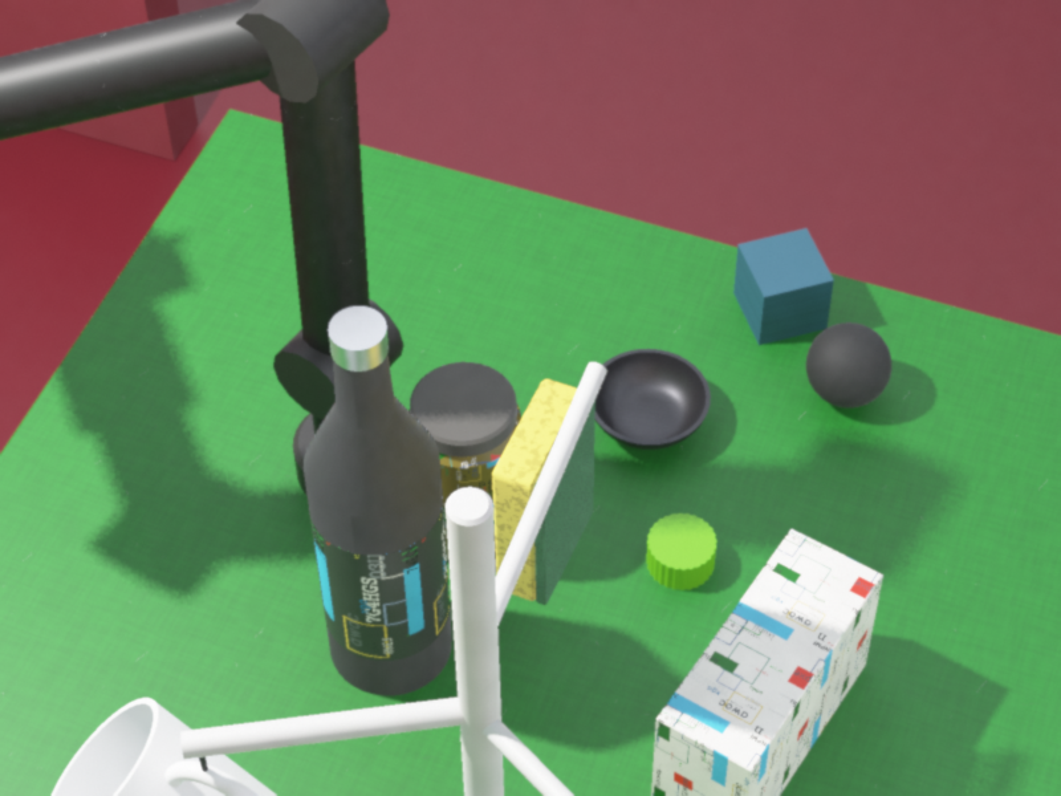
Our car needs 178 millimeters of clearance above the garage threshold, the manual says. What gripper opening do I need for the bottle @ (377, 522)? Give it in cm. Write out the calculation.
Depth ≈ 126.7 cm
Endpoints: (309, 506), (441, 496)
Size in pixels = √((441 - 309)² + (506 - 496)²) = 132 px
Focal length ≈ 2280 px
Actual size = depth × size in pixels / focal length = 126.7 × 132 / 2280 = 7.3 cm
